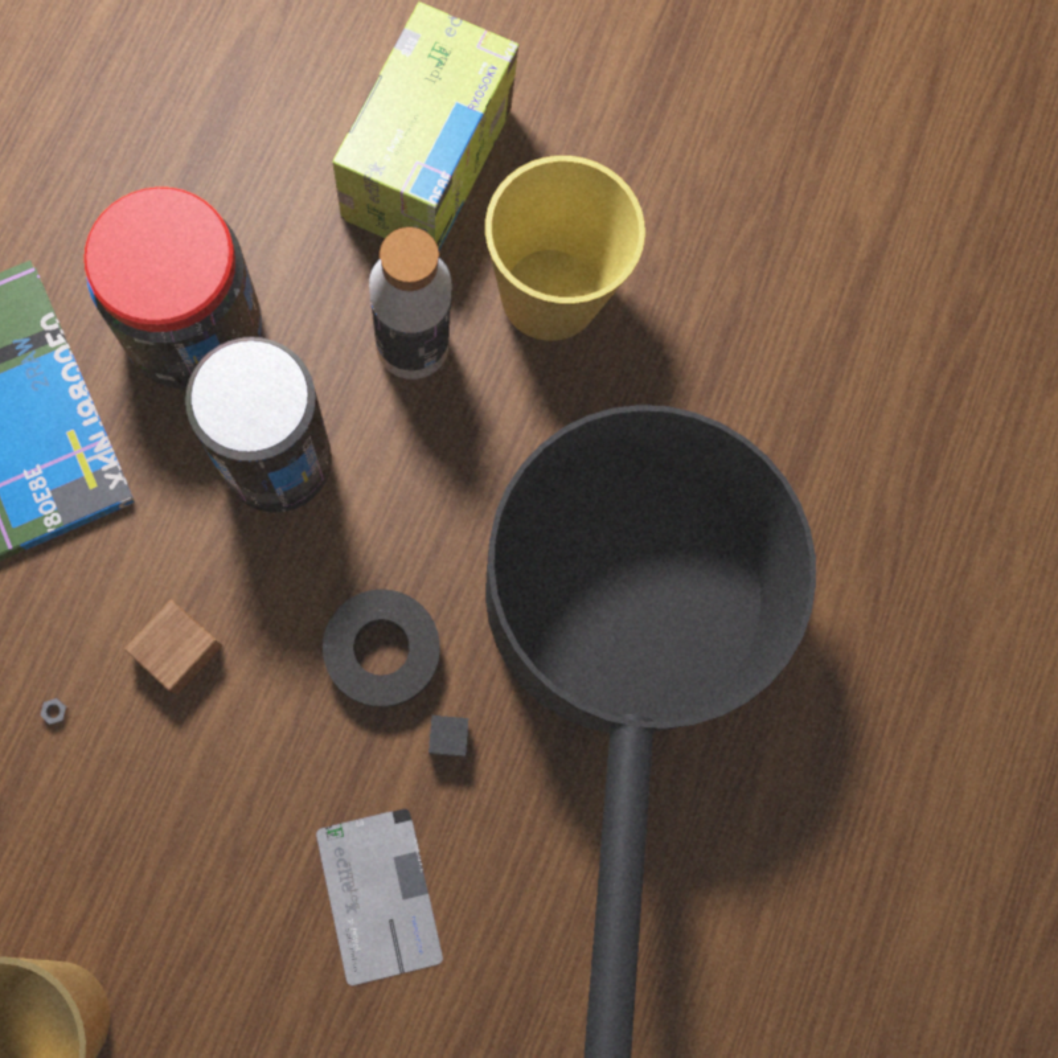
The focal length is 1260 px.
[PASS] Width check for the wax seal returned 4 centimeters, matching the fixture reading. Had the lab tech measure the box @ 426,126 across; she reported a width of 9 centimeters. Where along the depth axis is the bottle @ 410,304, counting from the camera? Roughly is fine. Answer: Approximately 75 centimeters
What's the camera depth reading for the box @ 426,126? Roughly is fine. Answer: Approximately 82 centimeters
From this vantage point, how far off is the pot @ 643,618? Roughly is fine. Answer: Approximately 83 centimeters
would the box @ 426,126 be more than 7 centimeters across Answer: Yes
